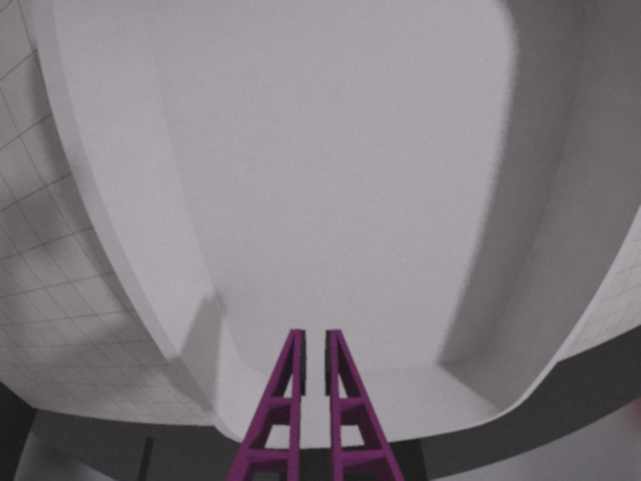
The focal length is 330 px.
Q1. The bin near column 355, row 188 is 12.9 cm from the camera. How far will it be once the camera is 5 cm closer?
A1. 7.9 cm.

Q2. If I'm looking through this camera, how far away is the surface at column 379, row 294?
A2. Approx. 16.5 cm.

